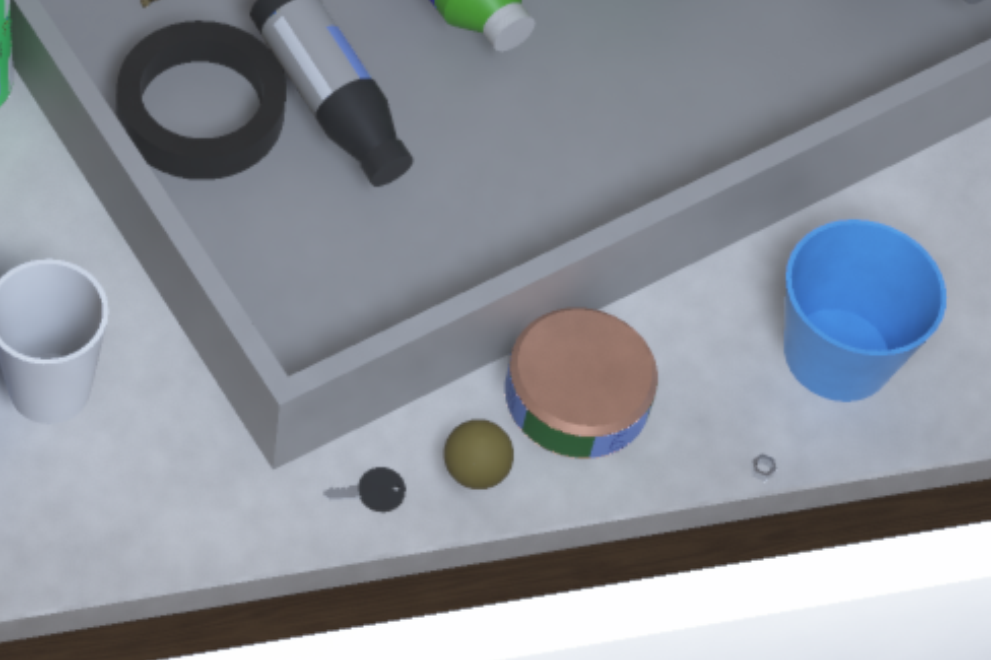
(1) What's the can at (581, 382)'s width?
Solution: Around 0.08 metres, I'd say.
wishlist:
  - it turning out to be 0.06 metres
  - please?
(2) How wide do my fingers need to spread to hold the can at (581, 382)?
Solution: Probably around 0.08 metres.
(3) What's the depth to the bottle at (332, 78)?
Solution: Looks like 1.69 metres.
